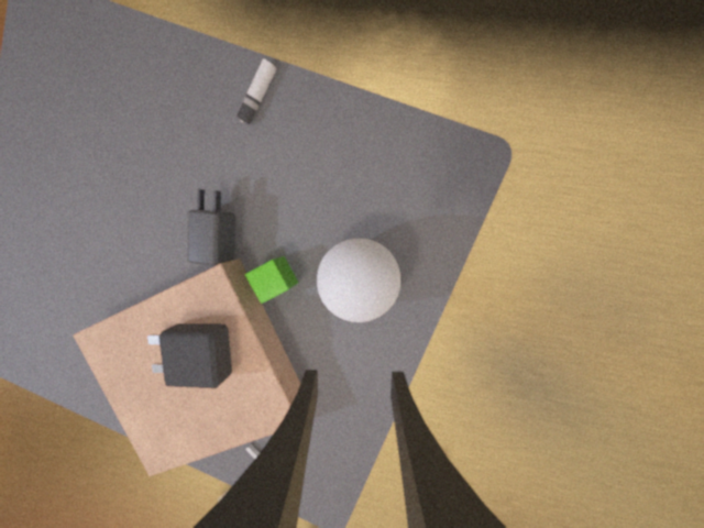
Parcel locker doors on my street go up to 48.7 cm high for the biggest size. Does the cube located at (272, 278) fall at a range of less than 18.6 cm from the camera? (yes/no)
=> No
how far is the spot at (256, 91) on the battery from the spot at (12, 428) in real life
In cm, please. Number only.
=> 41.1
